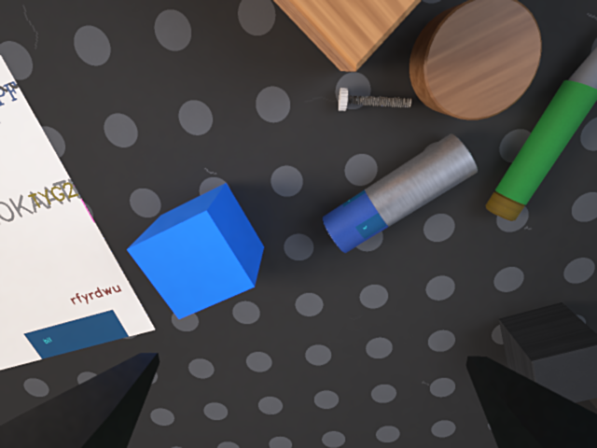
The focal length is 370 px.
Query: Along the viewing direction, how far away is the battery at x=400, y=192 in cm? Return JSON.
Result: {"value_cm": 16.5}
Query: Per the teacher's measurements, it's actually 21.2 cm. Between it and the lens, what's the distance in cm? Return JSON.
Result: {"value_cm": 21.2}
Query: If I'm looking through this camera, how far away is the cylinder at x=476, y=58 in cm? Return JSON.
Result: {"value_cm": 18.1}
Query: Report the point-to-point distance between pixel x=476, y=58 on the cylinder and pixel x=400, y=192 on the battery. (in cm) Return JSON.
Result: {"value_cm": 7.5}
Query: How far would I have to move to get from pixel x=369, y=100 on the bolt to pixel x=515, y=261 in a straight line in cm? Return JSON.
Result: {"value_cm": 15.3}
